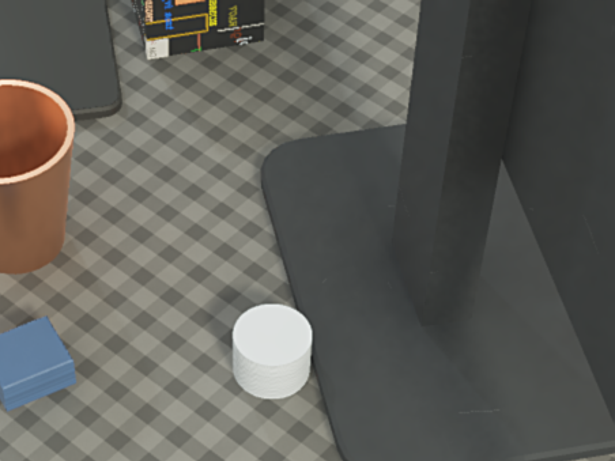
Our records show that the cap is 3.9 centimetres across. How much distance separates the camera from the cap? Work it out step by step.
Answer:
Physical size ≈ 3.9 cm (from the question)
Edges: (233, 351), (309, 351)
Size in the image = 309 - 233 = 76 px
Focal length ≈ 1620 px
Depth = focal length · physical size / size in the image = 1620 · 3.9 / 76 = 83.1 cm
